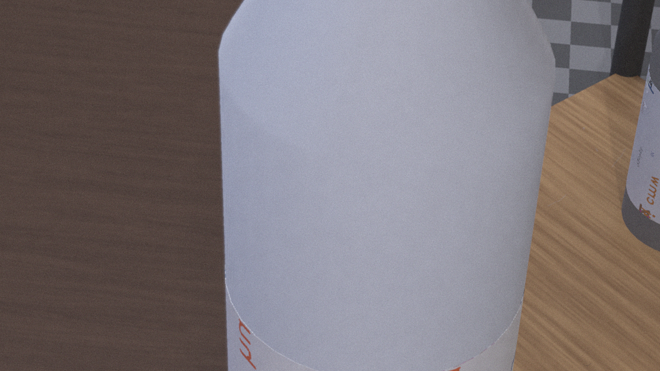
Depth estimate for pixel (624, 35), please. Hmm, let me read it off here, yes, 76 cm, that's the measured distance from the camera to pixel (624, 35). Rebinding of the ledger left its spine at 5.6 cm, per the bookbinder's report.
76 cm
